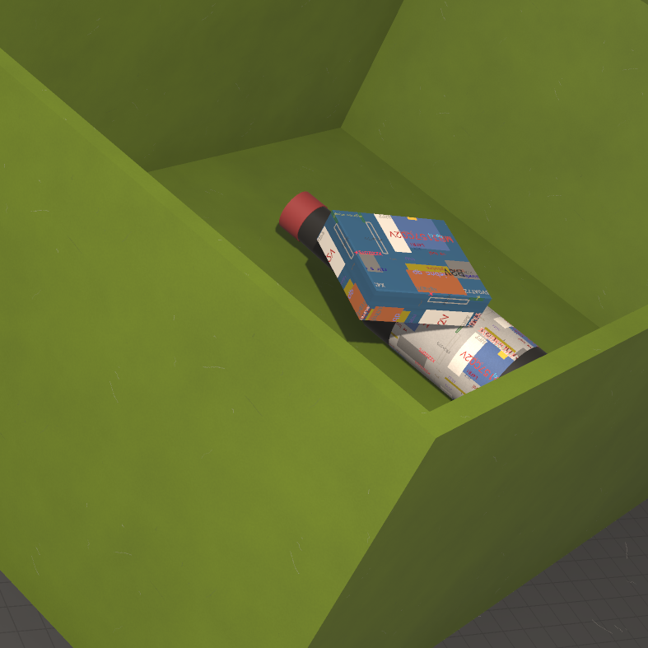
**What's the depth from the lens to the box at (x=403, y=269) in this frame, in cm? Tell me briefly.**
The camera is 97.6 centimeters from the box at (x=403, y=269).

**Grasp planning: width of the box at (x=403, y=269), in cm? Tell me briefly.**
About 9.3 centimeters.

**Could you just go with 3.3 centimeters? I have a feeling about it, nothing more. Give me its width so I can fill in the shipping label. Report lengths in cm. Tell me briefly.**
Roughly 9.3 centimeters.

